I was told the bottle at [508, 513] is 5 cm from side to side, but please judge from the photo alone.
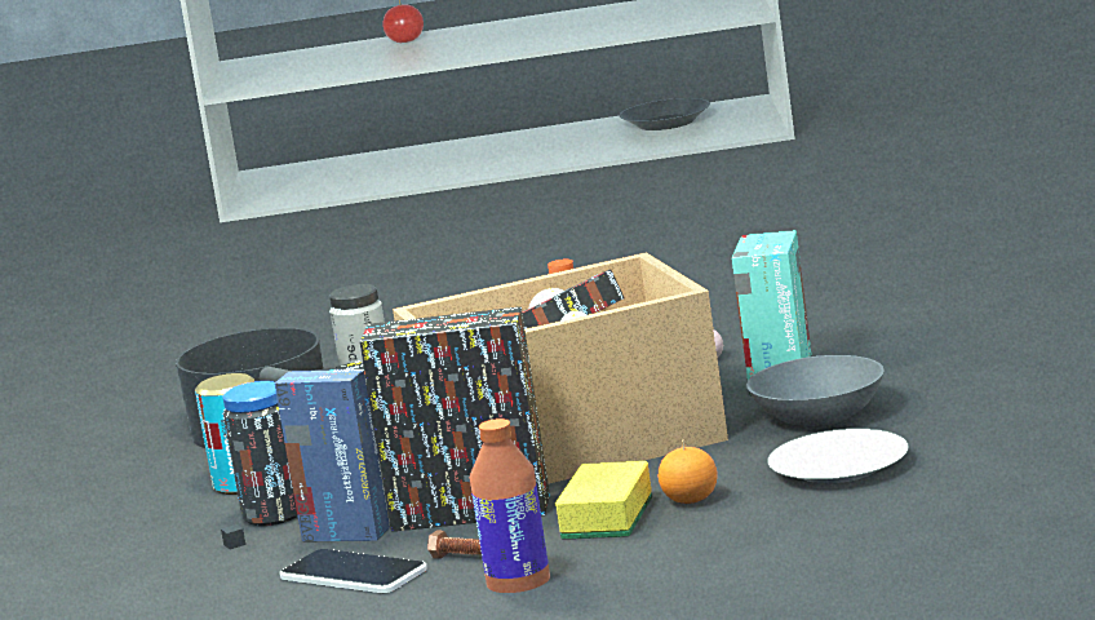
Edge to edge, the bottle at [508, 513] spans 6 cm.
